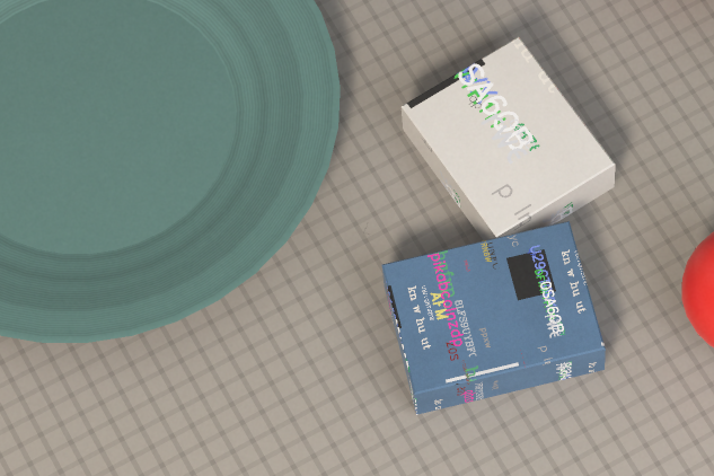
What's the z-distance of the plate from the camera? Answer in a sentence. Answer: Relative to the camera, the plate sits at a depth of 1.52 meters.
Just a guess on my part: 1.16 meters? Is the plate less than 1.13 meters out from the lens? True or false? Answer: false
